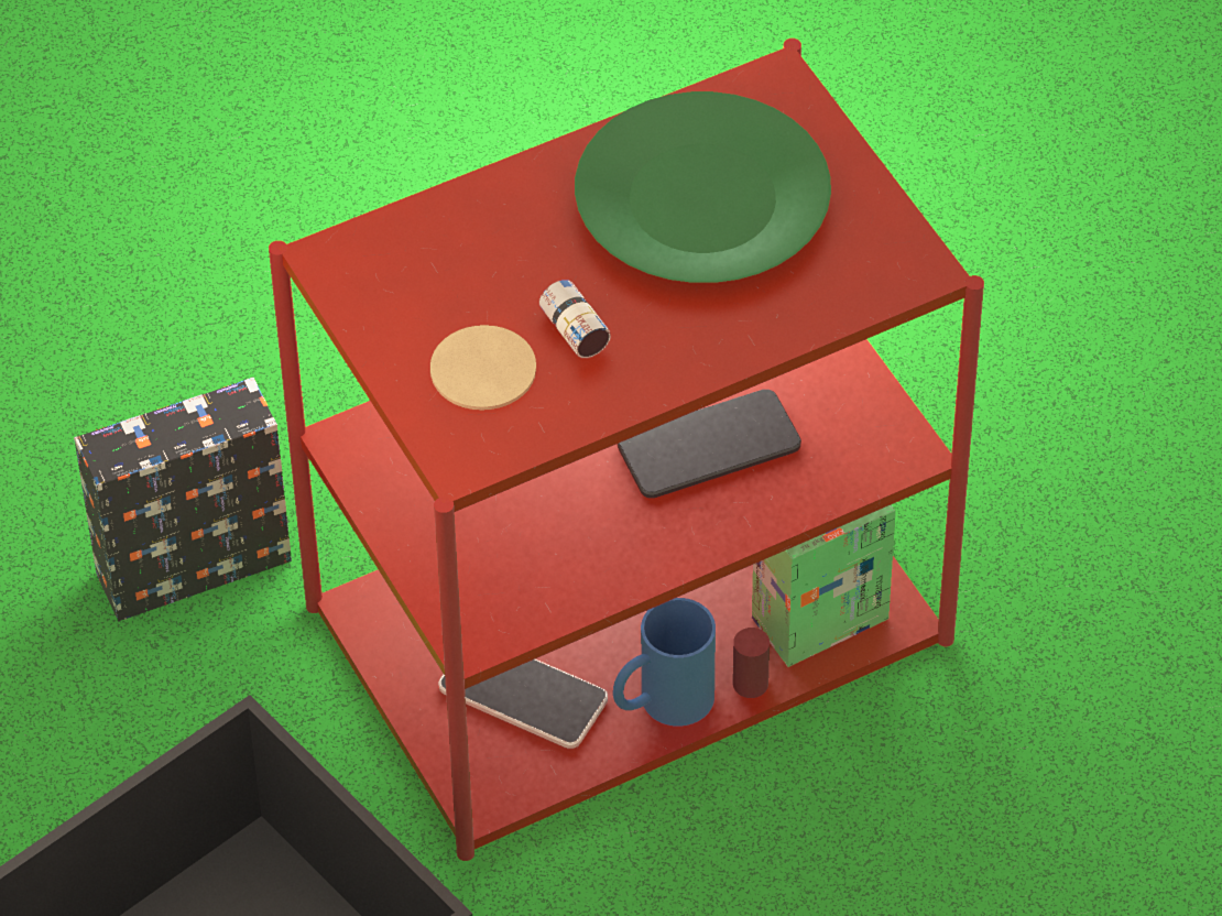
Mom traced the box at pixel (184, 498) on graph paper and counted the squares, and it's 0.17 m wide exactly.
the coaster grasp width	0.08 m
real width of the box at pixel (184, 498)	0.17 m
